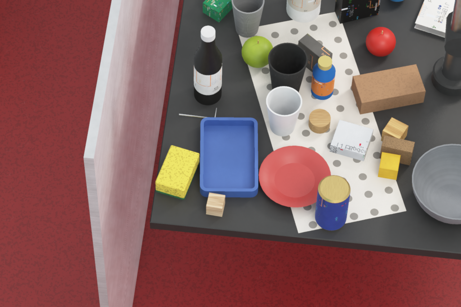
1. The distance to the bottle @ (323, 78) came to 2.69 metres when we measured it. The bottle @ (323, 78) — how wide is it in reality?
0.03 metres
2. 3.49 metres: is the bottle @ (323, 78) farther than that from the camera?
no
